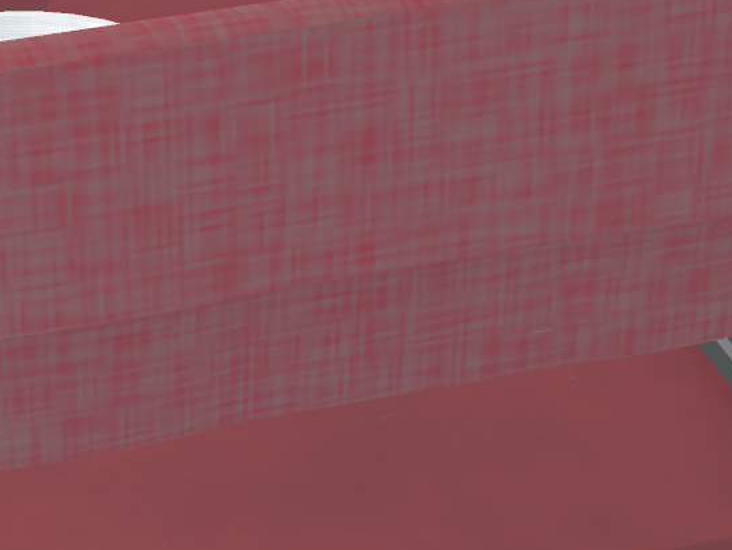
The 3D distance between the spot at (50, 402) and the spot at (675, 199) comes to 6.1 inches.
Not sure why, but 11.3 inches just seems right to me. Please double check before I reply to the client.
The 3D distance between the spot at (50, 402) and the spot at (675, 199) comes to 6.1 inches.
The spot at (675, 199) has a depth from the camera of 30.1 inches.
